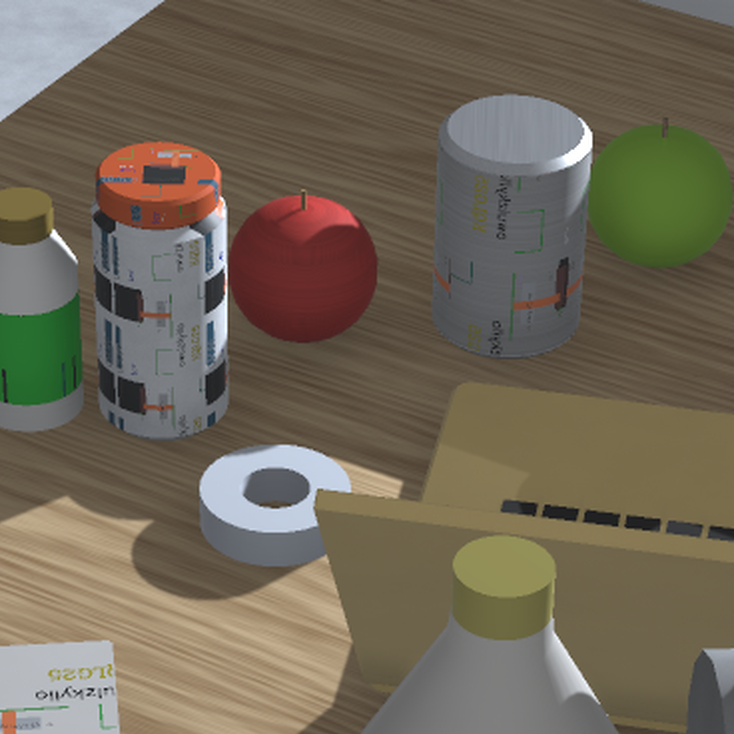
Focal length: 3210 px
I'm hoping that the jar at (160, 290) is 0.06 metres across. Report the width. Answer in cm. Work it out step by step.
Distance from the camera ≈ 147.9 cm
Endpoints: (95, 291), (226, 290)
Size in the image = √((226 - 95)² + (291 - 290)²) = 131 px
Real size = distance from the camera × size in the image / focal length = 147.9 × 131 / 3210 = 6.0 cm
